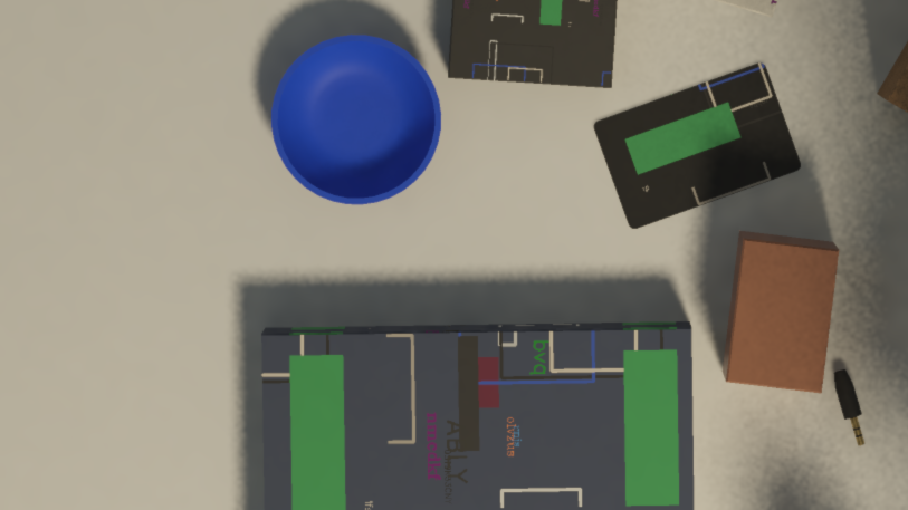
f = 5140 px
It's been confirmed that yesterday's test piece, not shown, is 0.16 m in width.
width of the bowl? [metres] I'd say 0.08 m.
